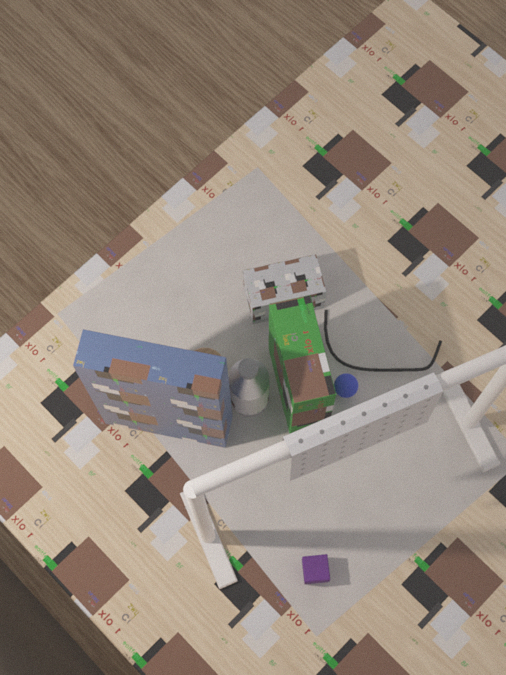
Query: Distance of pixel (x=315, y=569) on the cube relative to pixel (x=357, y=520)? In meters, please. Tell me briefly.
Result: roughly 0.11 metres
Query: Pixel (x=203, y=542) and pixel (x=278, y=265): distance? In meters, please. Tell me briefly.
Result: ~0.46 metres
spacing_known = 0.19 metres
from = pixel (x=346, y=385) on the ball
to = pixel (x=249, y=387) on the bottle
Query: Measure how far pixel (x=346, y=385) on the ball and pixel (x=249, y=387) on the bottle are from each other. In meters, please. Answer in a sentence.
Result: That's given as 0.19 metres.
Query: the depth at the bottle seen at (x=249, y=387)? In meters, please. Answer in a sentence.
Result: It's 1.63 metres away.
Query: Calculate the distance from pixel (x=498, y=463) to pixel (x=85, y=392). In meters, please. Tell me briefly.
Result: 0.69 metres
